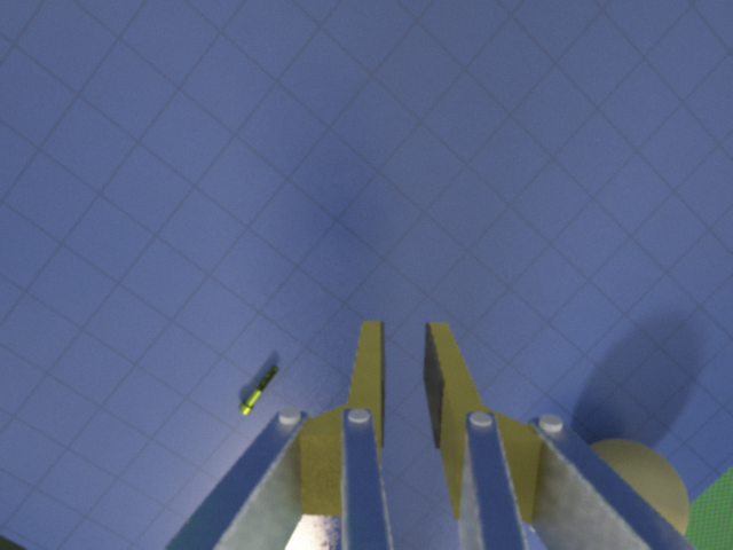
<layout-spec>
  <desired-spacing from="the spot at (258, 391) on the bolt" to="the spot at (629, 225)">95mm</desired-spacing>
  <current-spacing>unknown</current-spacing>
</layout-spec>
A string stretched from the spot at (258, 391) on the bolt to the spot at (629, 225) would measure 236mm.
